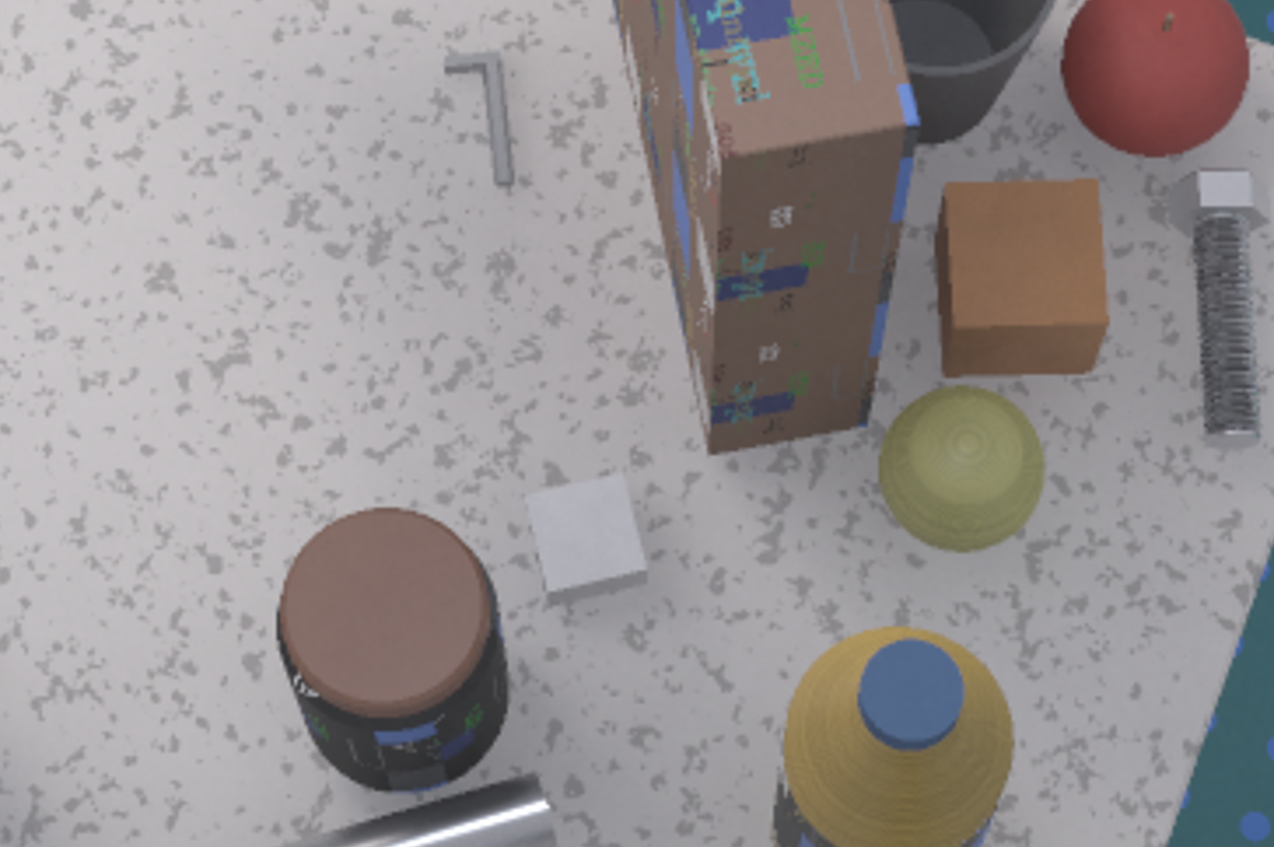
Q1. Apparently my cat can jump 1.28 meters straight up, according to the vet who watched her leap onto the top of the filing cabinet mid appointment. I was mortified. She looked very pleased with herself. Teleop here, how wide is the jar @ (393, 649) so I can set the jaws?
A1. Something like 0.068 meters.

